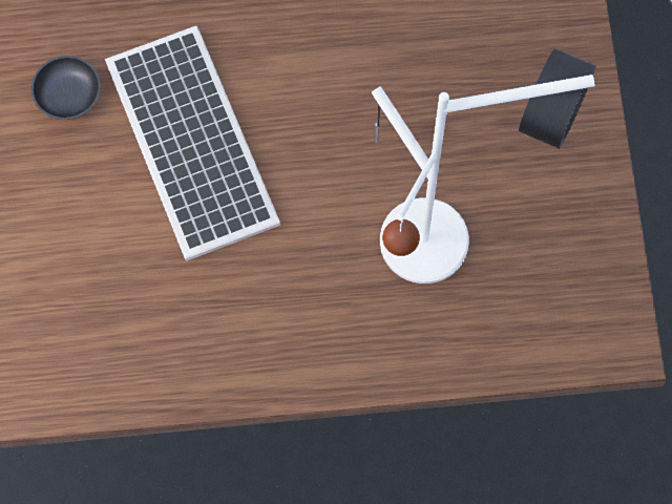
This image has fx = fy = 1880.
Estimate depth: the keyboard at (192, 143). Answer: 2.45m
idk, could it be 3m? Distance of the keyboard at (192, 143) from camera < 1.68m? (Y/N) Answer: N
